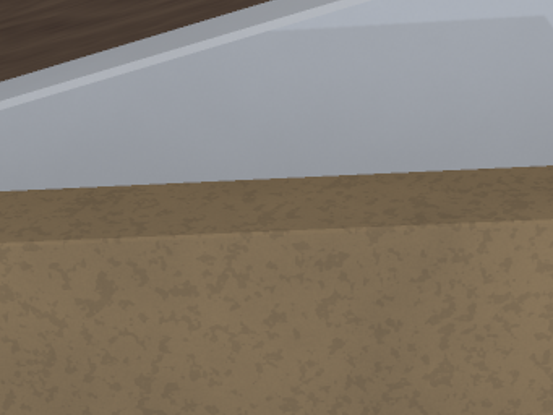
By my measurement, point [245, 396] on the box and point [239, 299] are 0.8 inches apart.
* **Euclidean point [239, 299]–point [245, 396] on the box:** 0.8 inches
